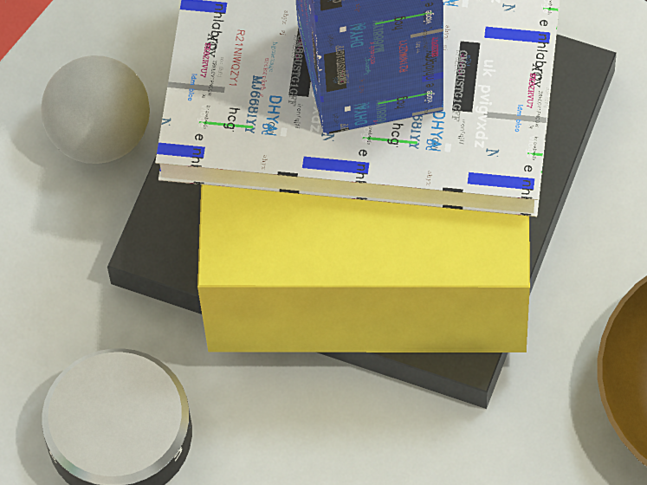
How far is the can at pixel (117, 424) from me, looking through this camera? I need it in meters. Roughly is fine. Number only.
2

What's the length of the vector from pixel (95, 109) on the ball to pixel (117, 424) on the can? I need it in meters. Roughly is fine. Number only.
0.2

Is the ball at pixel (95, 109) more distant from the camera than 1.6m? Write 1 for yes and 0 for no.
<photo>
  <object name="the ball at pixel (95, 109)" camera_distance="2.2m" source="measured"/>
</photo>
1

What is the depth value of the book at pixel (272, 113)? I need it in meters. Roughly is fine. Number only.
2.1

